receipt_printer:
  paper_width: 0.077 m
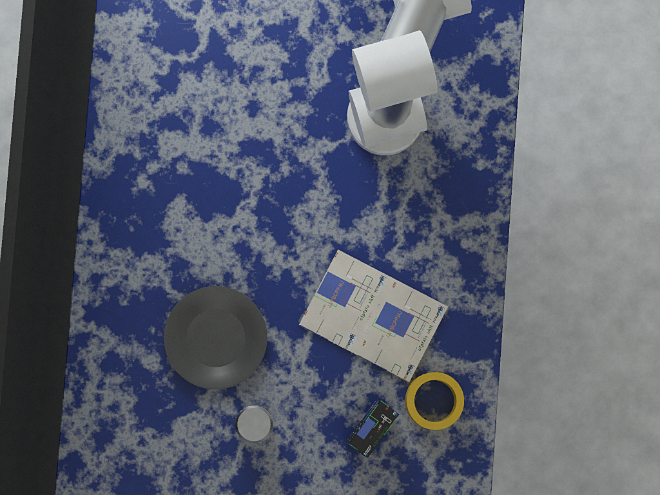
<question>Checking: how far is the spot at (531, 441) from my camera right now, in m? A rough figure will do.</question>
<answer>4.4 m</answer>
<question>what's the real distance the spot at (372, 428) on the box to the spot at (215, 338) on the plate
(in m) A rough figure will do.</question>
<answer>0.4 m</answer>
